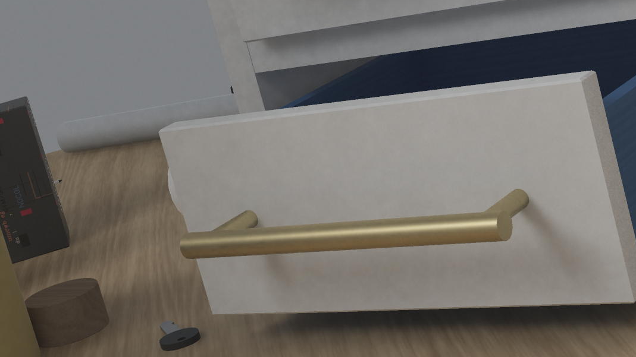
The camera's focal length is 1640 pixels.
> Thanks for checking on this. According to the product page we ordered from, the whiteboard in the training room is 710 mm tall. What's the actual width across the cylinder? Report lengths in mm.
Looks like 36 mm.
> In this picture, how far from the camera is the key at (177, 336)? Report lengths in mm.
Estimated at 756 mm.
